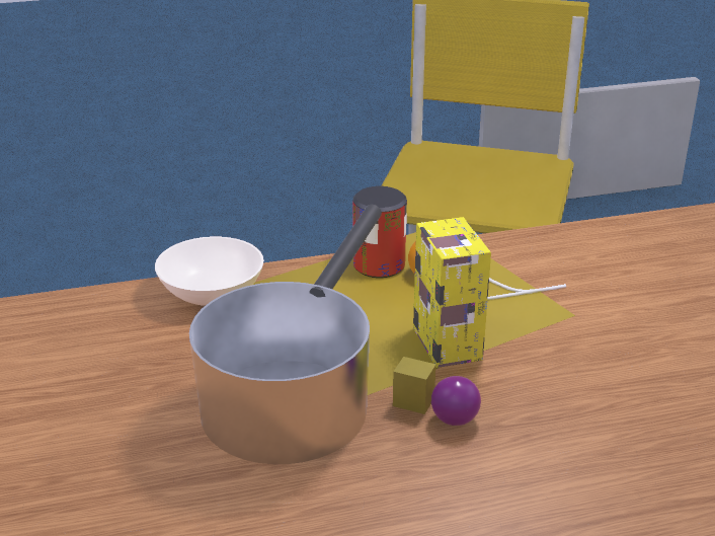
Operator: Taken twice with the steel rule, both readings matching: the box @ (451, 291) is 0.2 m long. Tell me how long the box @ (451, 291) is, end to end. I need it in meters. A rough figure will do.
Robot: 0.2 m
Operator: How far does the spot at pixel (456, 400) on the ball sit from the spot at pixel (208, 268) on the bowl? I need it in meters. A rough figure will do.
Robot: 0.5 m
